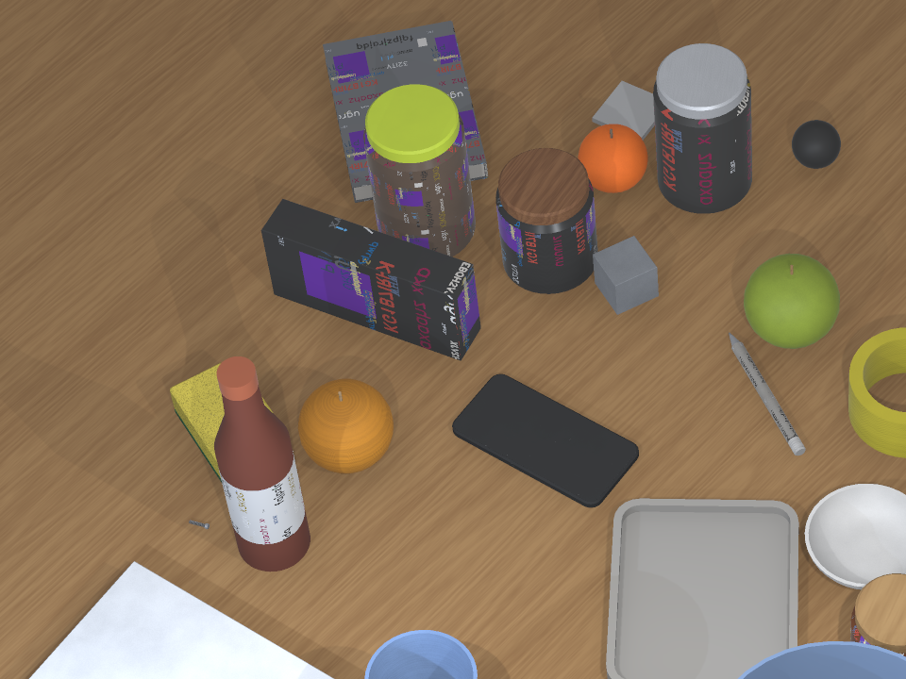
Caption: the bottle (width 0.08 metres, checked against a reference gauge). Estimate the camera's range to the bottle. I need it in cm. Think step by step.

Physical size = 8.0 cm (as stated)
Endpoints: (220, 472), (293, 455)
Size in pixels = √((293 − 220)² + (472 − 455)²) = 75 px
Focal length ≈ 3270 px
Distance = focal length × physical size ÷ size in pixels = 3270 × 8.0 ÷ 75 = 348.8 cm
